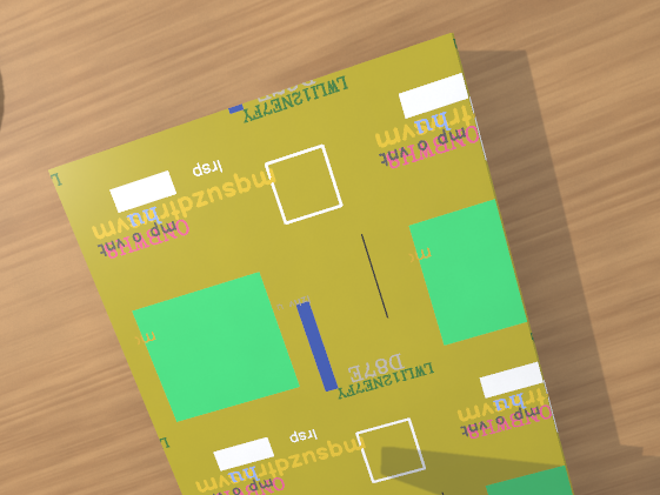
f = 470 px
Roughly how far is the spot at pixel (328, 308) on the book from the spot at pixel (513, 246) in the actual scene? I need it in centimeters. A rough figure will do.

9

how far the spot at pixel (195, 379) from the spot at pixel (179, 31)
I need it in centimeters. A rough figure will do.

15

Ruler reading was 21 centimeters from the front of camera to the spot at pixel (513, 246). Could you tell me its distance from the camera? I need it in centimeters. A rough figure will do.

21

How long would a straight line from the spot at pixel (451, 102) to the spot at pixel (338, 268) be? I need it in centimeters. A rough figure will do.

8

